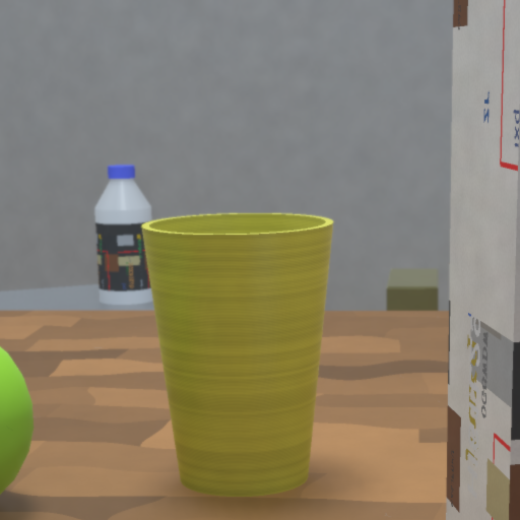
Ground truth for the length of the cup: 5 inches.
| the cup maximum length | 5 inches. |
